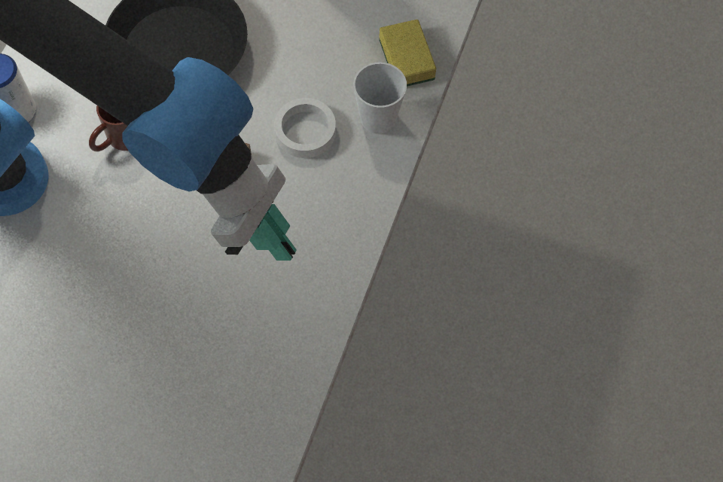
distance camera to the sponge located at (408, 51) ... 1.798 metres.
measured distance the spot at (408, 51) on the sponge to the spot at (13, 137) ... 0.648 metres.
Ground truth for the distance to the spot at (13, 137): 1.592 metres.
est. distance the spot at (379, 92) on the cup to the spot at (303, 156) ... 0.164 metres.
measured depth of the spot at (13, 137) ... 1.592 metres.
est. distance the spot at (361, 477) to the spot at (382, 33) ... 1.025 metres.
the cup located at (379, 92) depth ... 1.764 metres.
